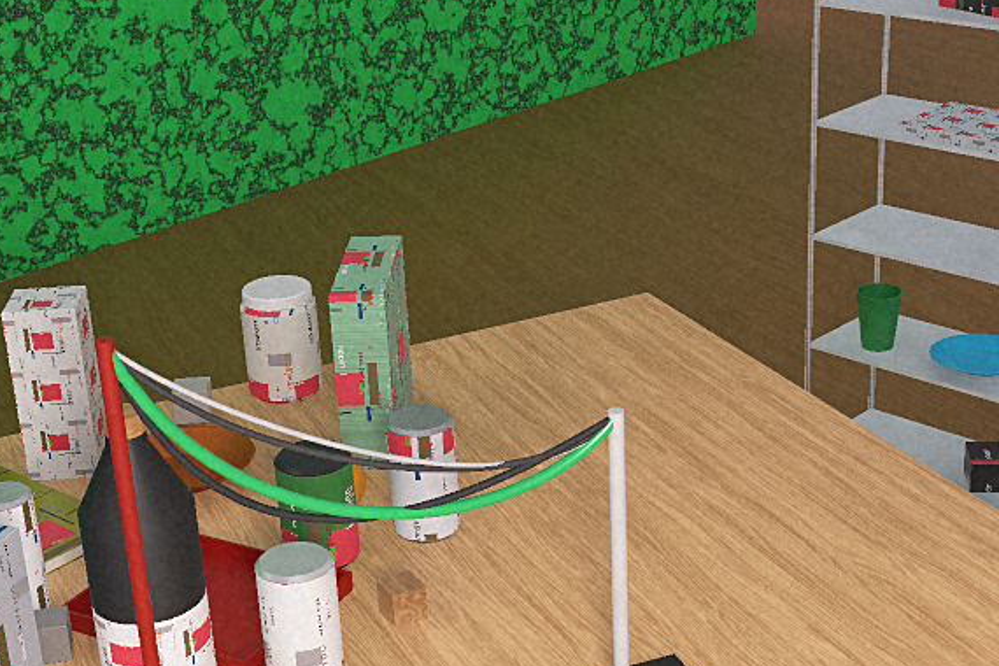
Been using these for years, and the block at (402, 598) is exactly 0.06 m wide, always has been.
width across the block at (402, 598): 0.06 m.
